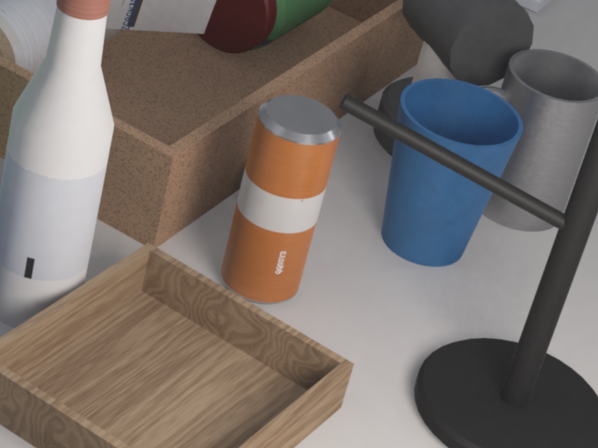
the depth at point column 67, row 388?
approximately 115 centimetres

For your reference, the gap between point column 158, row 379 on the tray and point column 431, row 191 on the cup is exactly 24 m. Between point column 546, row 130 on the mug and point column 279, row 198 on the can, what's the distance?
approximately 23.9 centimetres

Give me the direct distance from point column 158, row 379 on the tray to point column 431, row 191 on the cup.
24 m can't be right. It looks like about 24.3 centimetres.

